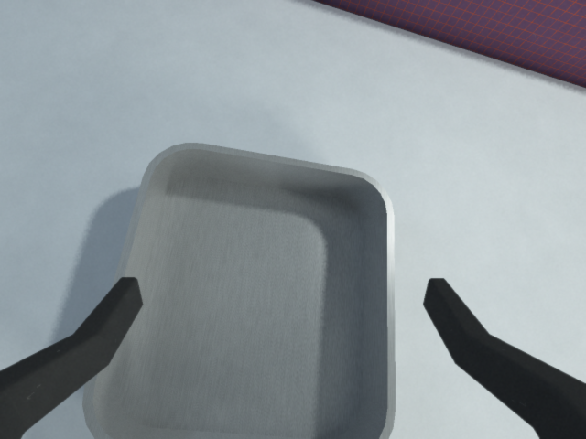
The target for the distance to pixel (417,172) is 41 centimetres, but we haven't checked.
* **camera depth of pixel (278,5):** 54.9 centimetres
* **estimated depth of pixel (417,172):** 48.5 centimetres
